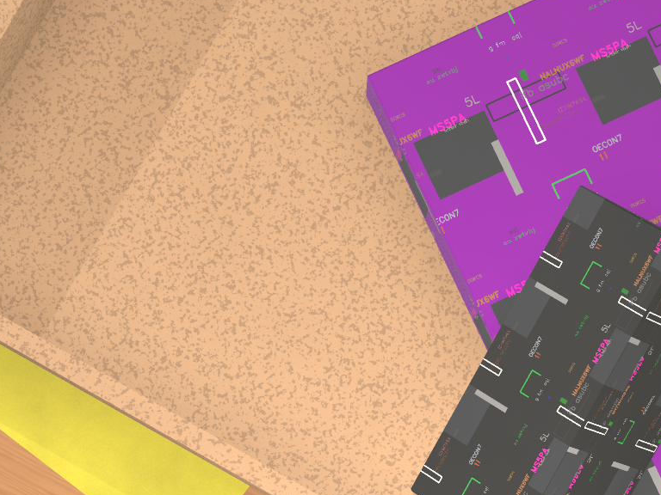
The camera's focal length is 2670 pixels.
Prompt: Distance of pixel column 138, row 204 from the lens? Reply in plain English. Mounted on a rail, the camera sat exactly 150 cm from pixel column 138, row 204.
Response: It's 150 cm away.

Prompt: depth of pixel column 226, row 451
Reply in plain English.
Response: It's 141 cm away.

